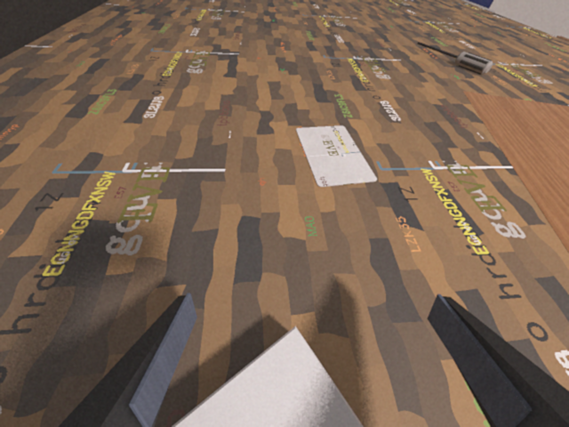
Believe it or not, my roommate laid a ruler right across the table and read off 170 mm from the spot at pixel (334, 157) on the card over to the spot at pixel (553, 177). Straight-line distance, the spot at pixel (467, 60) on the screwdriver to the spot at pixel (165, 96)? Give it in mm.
380 mm.

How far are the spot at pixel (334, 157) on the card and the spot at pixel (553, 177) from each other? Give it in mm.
170 mm.

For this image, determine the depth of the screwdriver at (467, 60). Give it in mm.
296 mm.

